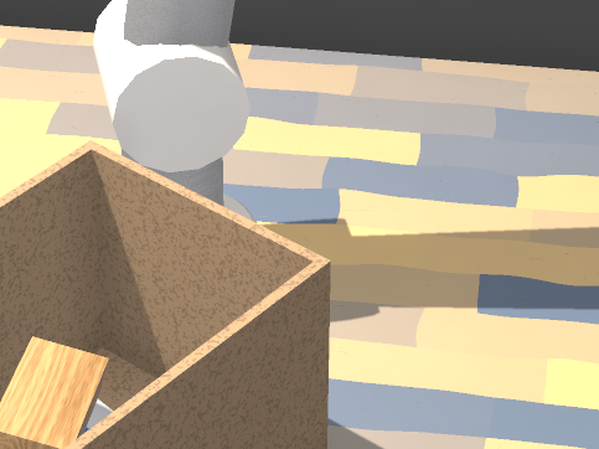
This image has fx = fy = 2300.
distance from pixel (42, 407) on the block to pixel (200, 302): 0.18 m
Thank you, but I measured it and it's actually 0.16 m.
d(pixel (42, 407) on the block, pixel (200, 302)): 0.16 m
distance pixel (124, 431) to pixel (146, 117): 0.27 m
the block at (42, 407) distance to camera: 1.22 m
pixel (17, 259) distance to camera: 1.34 m
